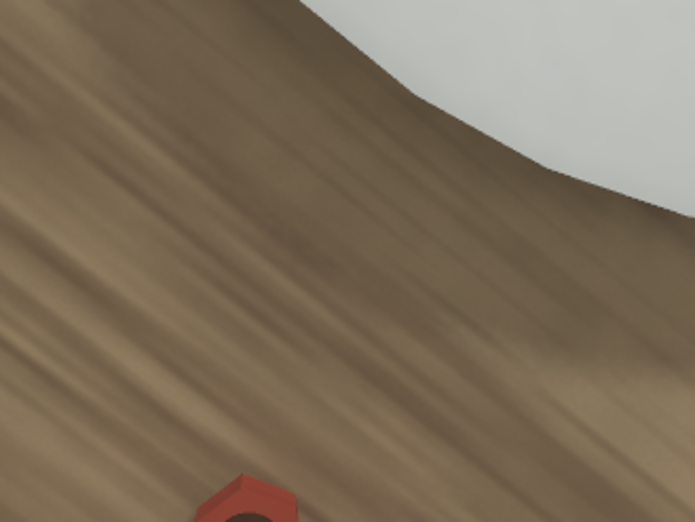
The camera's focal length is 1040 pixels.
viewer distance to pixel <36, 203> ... 12.9 cm
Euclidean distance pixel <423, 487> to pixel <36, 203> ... 6.1 cm
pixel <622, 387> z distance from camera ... 13.5 cm
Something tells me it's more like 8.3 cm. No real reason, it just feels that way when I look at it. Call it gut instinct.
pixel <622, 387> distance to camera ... 13.5 cm
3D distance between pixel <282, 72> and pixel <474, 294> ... 3.7 cm
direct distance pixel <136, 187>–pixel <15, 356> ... 2.7 cm
